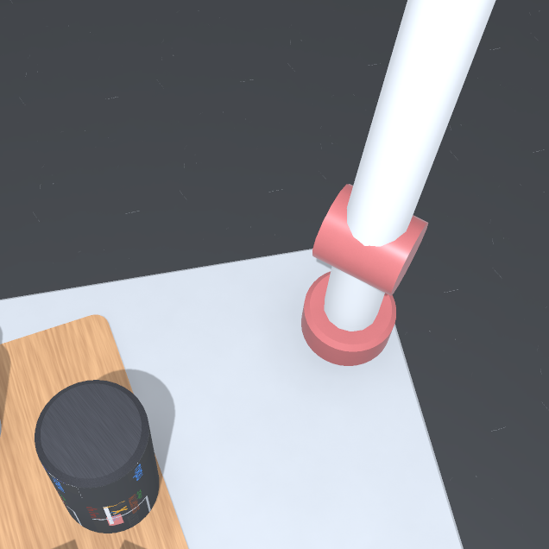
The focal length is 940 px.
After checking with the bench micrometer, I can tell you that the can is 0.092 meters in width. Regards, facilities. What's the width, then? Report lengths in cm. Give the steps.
Real size ~ 9.2 cm (given)
So the width is 9.2 cm.
